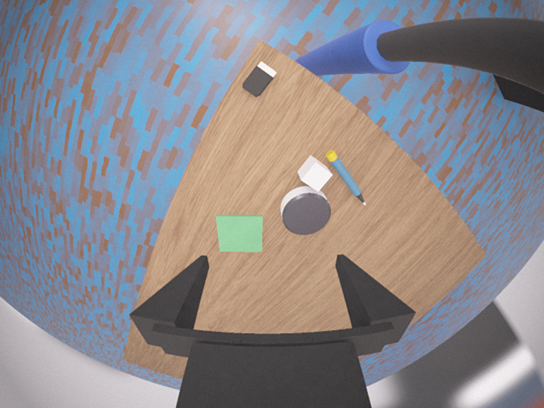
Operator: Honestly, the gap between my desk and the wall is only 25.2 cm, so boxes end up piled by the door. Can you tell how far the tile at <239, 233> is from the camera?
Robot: The tile at <239, 233> sits about 42.8 cm away.
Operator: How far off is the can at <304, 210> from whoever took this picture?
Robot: 37.6 cm from the camera.
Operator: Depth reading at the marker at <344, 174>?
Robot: Around 36.9 cm.
